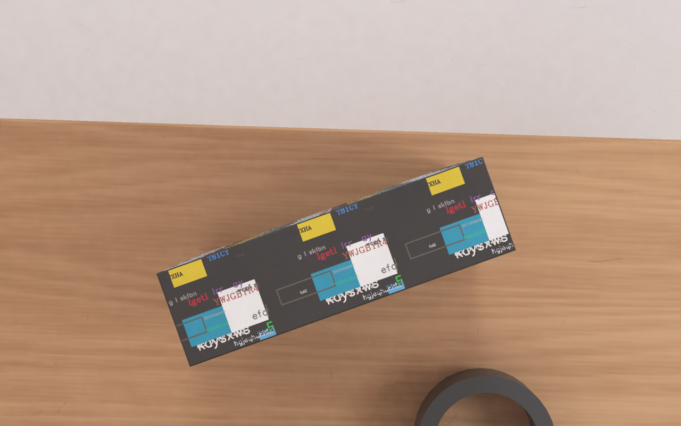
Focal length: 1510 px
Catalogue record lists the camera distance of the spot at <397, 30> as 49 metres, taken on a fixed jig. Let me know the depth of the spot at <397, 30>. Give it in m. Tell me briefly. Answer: About 1.844 metres, going by the photo. Is 49 metres a typo?
